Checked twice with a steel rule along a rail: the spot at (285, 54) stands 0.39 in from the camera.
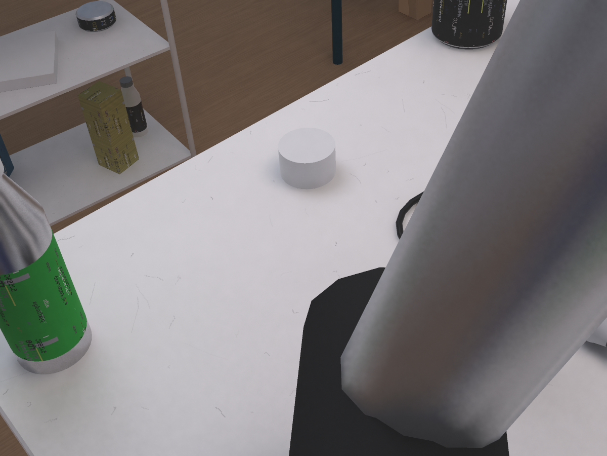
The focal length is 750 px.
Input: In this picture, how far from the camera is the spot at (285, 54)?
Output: I think there's been a mix-up: it looks like 85.1 in, not 0.39 in.
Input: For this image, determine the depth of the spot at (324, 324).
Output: 13.7 in
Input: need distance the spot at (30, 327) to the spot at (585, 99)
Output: 15.5 in
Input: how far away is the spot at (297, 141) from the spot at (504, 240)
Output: 17 in
